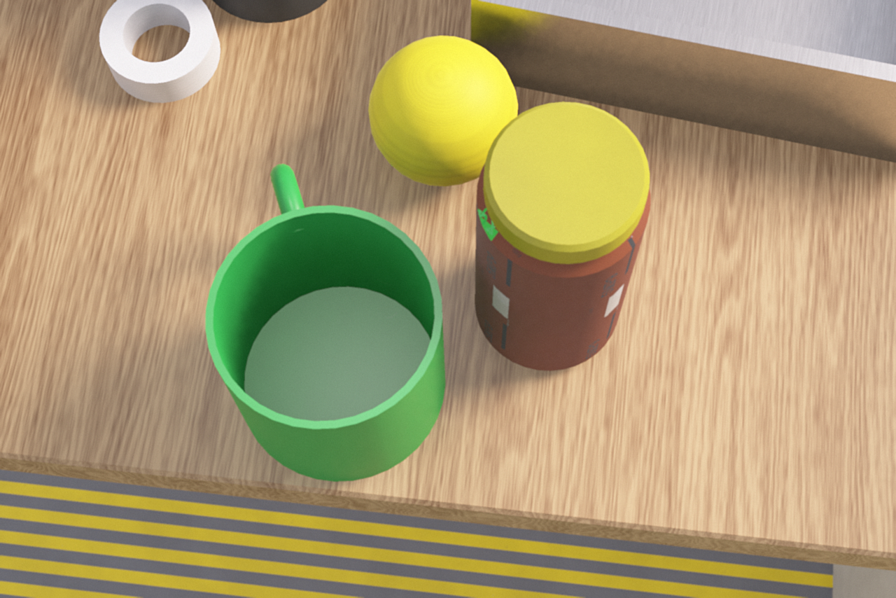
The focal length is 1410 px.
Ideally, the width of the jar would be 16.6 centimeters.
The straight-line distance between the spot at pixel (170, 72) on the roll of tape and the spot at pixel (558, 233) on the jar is 24.6 centimeters.
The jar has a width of 6.2 centimeters.
